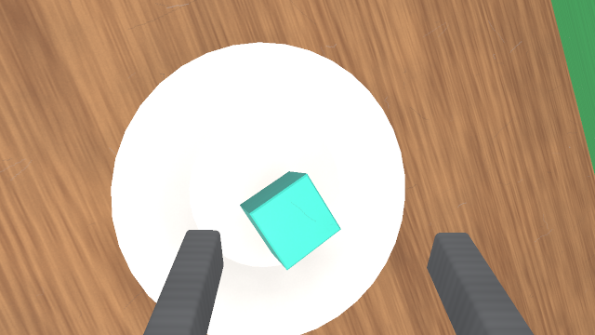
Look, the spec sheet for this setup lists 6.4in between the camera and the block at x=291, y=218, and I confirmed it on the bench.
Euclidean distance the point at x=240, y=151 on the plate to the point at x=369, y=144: 2.8in
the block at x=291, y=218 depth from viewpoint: 6.4in
